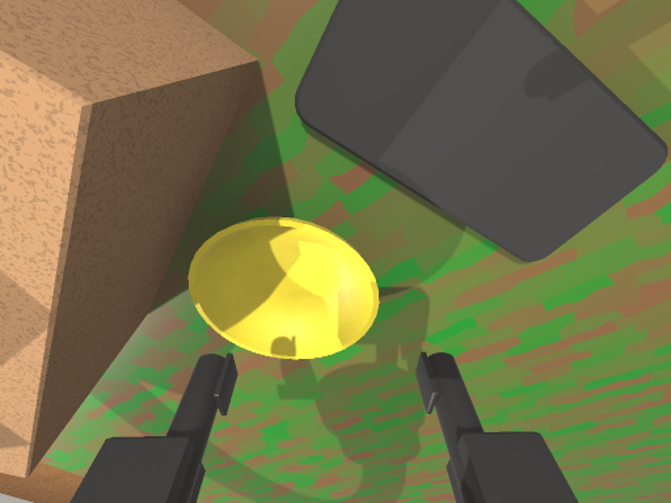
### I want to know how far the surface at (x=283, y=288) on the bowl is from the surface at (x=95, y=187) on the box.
I'd say 0.135 m.

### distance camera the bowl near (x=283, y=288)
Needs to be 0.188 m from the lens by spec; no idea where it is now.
It's about 0.186 m away.

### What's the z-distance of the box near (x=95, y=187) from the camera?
Looks like 0.056 m.

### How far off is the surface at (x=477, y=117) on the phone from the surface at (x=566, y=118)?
Roughly 0.035 m.

